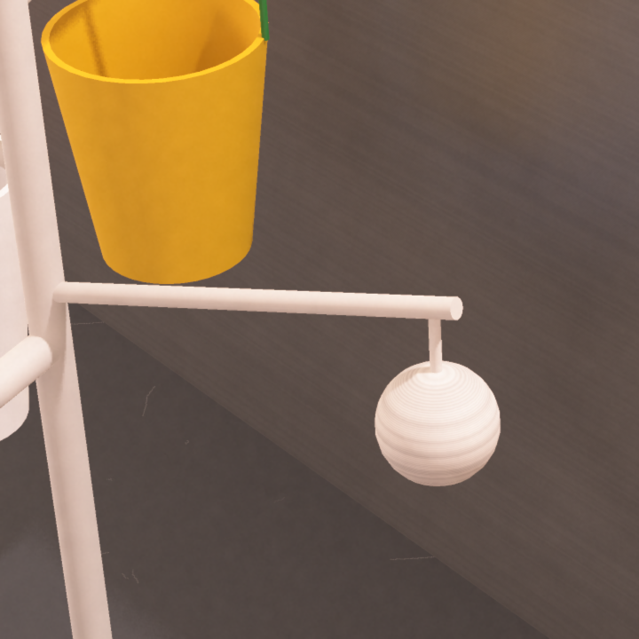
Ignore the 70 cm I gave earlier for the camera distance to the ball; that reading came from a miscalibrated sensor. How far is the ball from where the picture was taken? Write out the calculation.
Physical span: about 3.9 cm
Opposite edges: (375, 423), (499, 423)
Apparent span = 499 - 375 = 124 px
Focal length: about 2470 px
Distance from the camera = focal length * physical span / apparent span = 2470 * 3.9 / 124 = 77.7 cm
